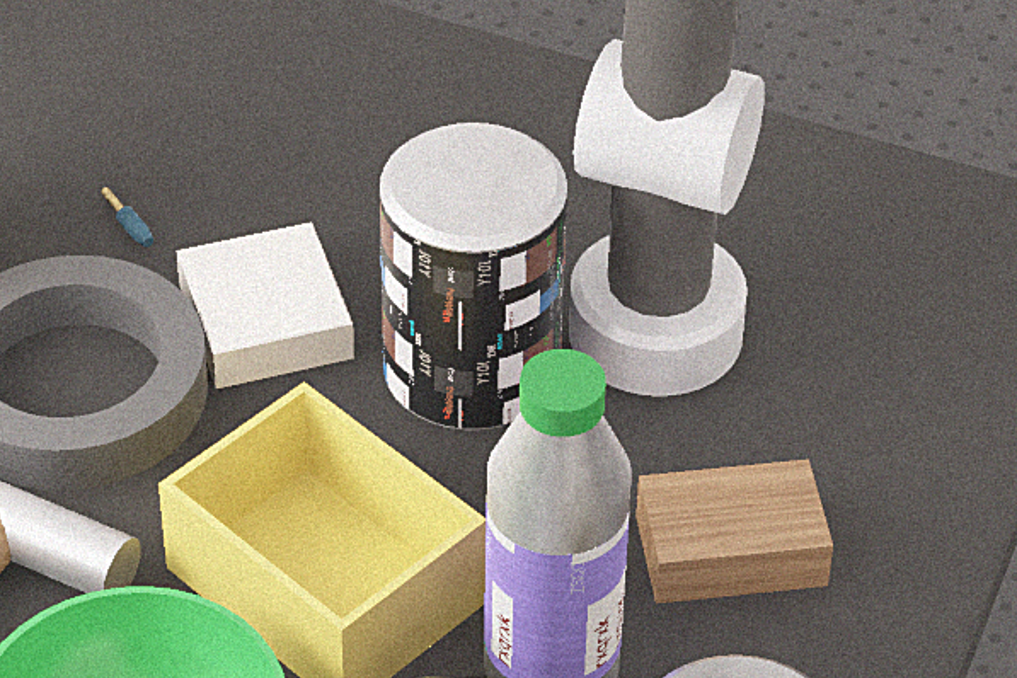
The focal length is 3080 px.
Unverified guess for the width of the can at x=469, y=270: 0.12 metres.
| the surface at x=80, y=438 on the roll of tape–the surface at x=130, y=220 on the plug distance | 0.144 metres |
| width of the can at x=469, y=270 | 0.072 metres |
